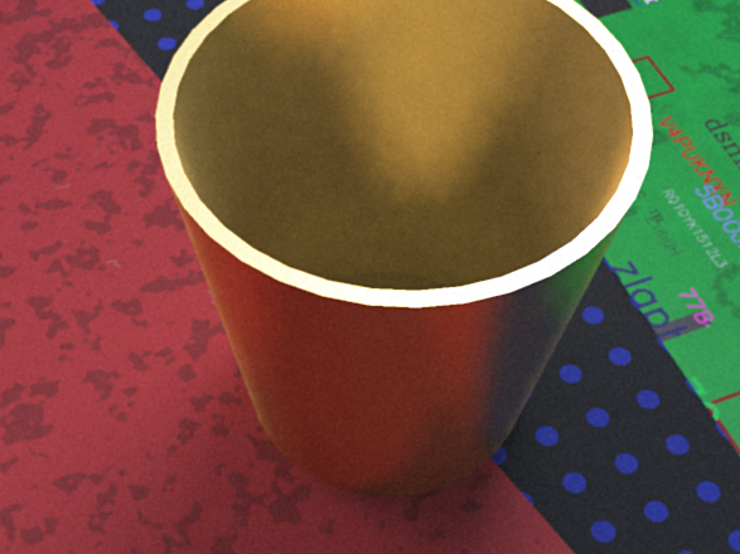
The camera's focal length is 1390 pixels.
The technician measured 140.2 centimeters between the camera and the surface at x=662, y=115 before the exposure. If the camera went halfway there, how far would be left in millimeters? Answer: That would be 701 millimeters.
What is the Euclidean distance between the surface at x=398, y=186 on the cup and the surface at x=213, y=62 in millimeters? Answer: The distance from the surface at x=398, y=186 on the cup to the surface at x=213, y=62 is 65 millimeters.
